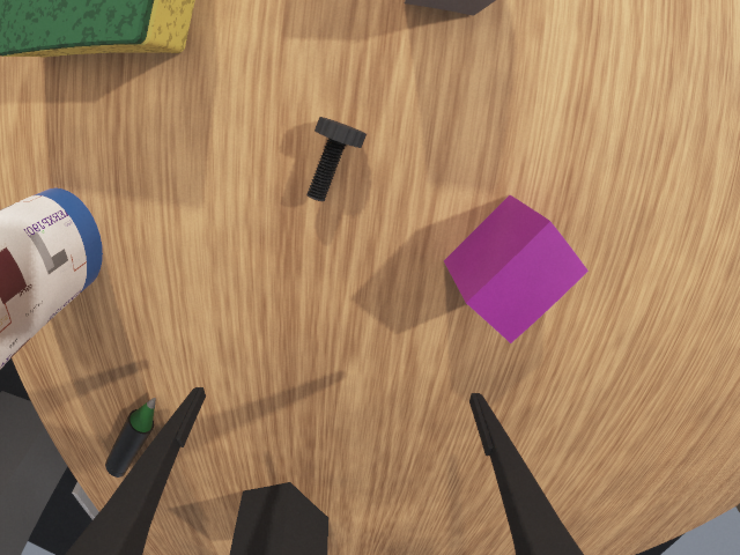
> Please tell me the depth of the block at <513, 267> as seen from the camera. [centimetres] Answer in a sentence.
It's 13.1 centimeters away.
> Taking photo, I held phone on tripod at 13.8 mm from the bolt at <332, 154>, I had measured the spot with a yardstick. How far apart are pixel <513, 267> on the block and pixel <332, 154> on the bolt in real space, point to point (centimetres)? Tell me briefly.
About 7.9 centimeters.
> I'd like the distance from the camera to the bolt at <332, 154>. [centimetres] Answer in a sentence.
I think there's been a mix-up: it looks like 13.8 centimeters, not 13.8 mm.
